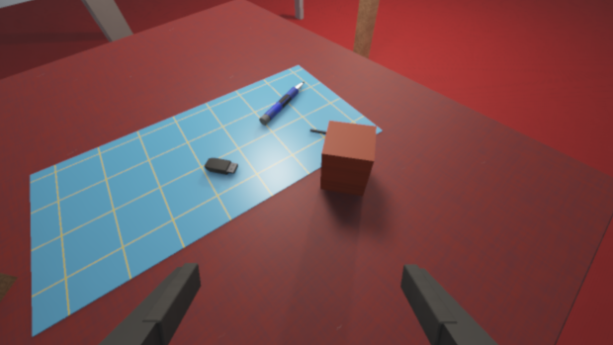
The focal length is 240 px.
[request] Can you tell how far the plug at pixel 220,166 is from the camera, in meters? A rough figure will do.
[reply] around 0.29 metres
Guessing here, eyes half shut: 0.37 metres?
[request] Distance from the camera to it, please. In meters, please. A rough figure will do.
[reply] around 0.29 metres
